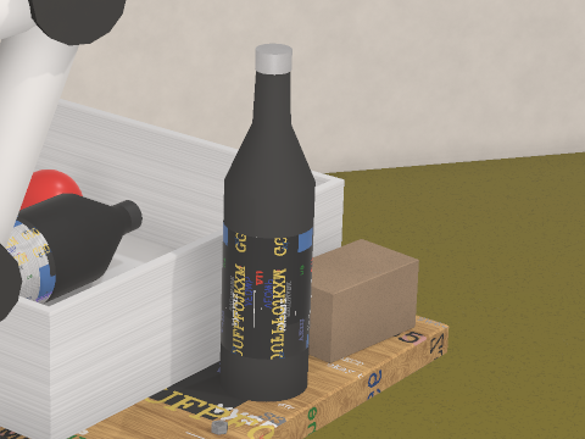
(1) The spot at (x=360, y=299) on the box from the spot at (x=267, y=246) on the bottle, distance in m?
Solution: 0.16 metres.
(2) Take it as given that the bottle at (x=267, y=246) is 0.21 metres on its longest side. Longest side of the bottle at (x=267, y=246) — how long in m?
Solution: 0.21 metres.
